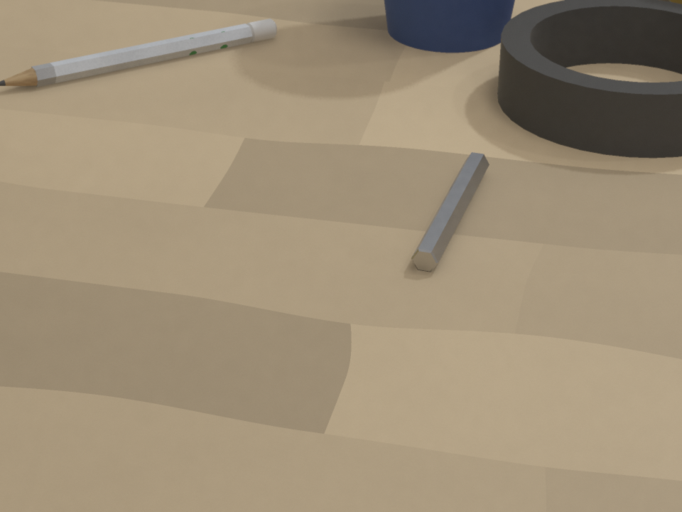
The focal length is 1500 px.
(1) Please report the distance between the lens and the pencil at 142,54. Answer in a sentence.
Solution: Its depth is about 58.8 centimetres.
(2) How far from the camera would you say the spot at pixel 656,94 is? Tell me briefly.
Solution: About 51.2 centimetres from the camera.
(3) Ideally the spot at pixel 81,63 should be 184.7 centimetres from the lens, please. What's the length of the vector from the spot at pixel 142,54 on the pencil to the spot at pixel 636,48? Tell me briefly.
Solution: Approximately 19.5 centimetres.
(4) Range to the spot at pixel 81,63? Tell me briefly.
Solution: Roughly 57.6 centimetres.
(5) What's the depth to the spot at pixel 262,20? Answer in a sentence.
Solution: It's 61.5 centimetres away.
